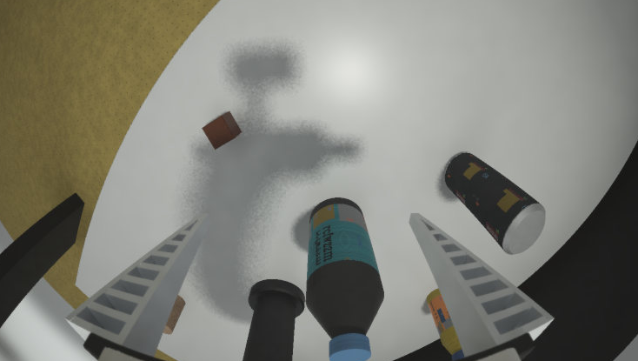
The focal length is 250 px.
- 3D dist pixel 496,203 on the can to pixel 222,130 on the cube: 268 mm
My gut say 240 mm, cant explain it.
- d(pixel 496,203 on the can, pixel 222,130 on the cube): 268 mm
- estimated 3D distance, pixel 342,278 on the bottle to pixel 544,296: 580 mm
